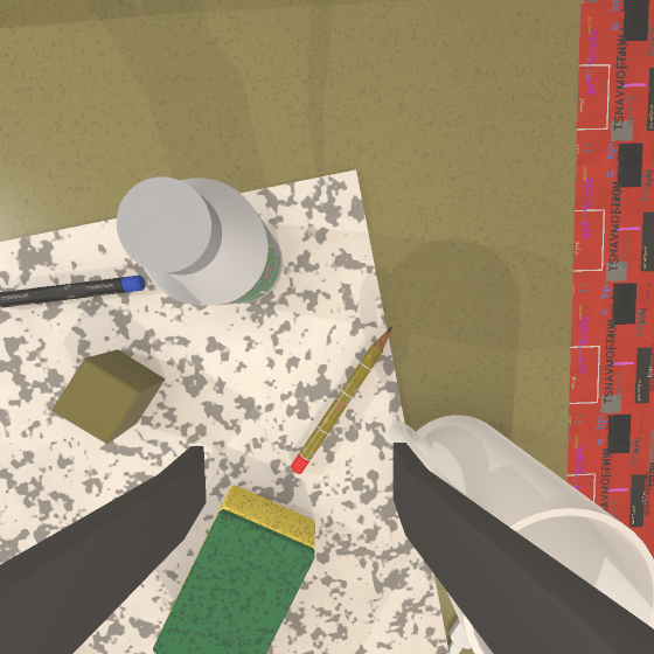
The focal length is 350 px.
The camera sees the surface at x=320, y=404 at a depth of 242 millimetres.
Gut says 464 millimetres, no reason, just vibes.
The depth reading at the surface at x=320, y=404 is 242 millimetres.
